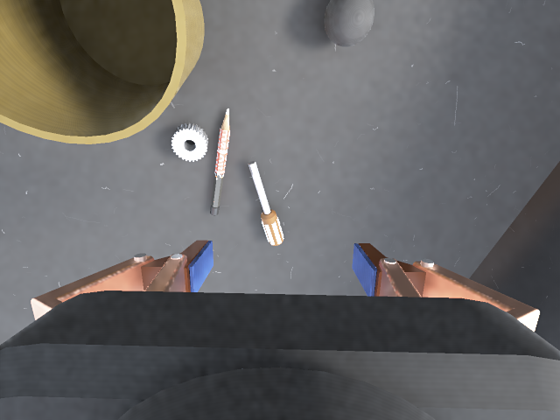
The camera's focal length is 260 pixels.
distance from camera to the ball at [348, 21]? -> 6.3 in
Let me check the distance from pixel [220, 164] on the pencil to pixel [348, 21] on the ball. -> 5.4 in
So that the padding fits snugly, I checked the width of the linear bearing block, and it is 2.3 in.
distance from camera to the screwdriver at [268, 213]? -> 10.2 in
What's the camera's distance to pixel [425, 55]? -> 8.3 in
